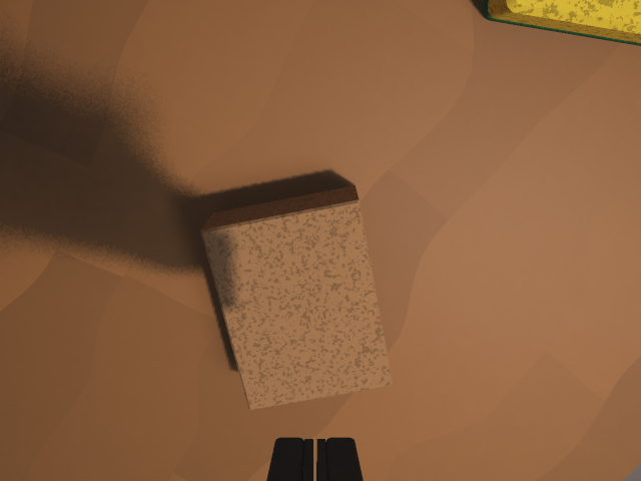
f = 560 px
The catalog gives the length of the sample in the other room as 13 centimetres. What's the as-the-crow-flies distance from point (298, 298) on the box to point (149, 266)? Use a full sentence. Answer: Measured in 3D, the distance from point (298, 298) on the box to point (149, 266) is 6 centimetres.
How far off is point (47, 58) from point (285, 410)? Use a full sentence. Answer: The straight-line distance between point (285, 410) and point (47, 58) is 15.2 centimetres.
